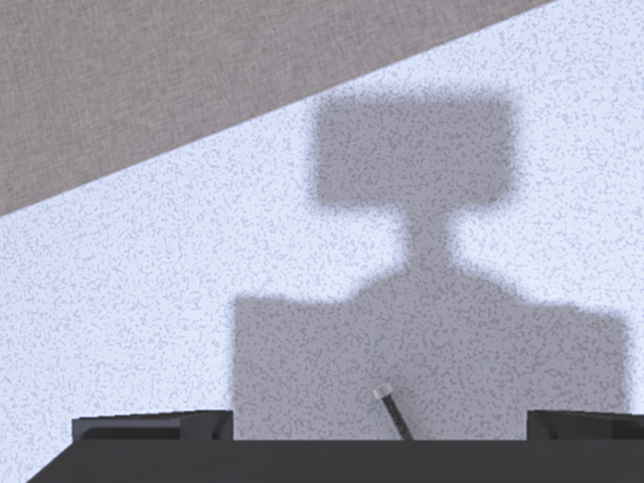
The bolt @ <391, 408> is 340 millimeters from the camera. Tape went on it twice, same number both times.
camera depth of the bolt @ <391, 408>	340 millimeters.
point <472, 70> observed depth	371 millimeters.
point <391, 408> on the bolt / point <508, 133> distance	179 millimeters.
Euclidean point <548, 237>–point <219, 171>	214 millimeters.
